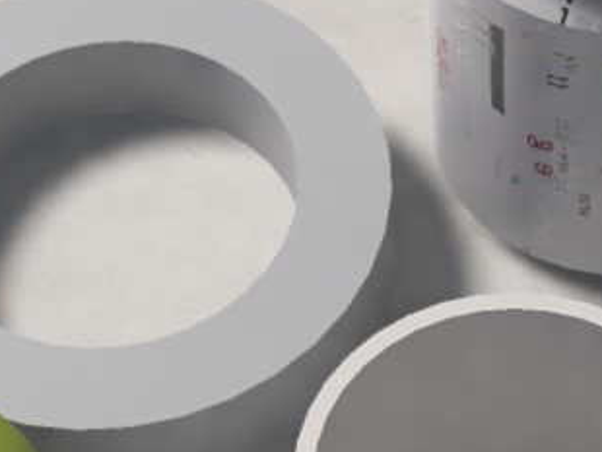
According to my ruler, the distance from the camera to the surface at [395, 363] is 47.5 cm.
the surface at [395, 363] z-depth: 47.5 cm
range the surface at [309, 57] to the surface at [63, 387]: 9.1 cm
